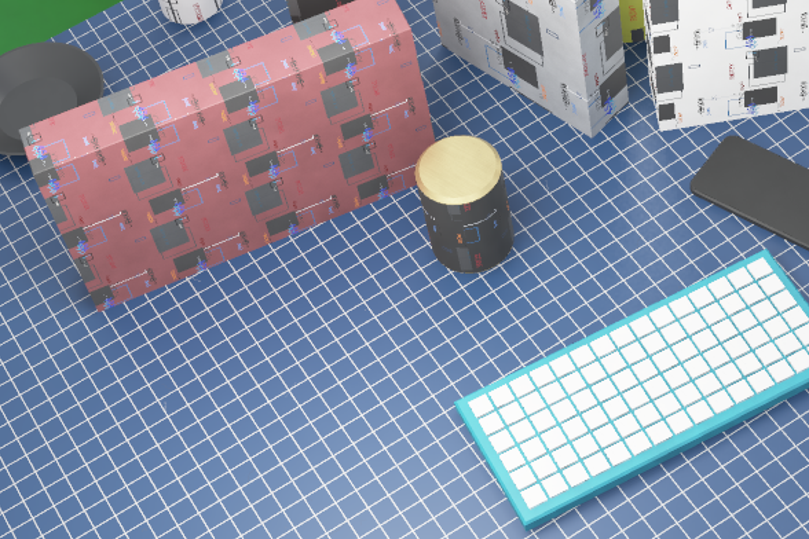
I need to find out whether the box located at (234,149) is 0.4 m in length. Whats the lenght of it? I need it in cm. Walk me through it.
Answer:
Distance ≈ 170.5 cm
Edges: (55, 222), (421, 81)
Span in pixels = √((421 − 55)² + (222 − 81)²) = 392 px
Focal length ≈ 2010 px
Real span = distance × span in pixels / focal length = 170.5 × 392 / 2010 = 33.3 cm
